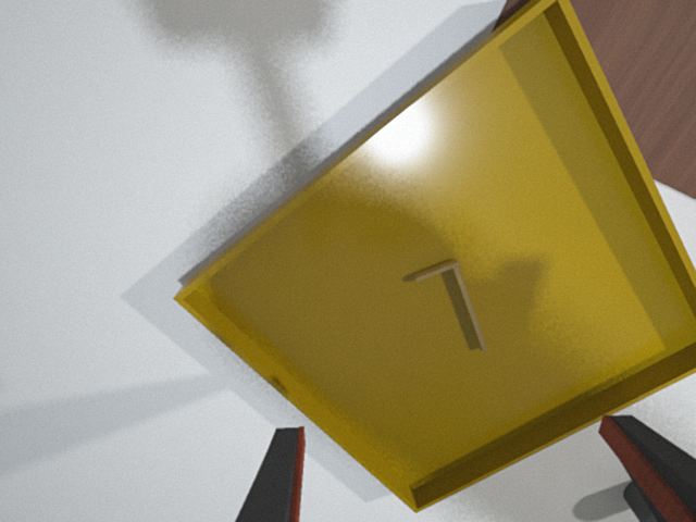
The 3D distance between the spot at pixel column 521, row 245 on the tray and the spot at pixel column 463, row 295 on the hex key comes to 0.034 m.
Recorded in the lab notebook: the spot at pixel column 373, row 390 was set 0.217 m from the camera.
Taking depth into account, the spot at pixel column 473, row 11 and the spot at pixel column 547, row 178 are 0.073 m apart.
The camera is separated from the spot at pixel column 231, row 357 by 0.211 m.
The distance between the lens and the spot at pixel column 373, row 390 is 0.217 m.
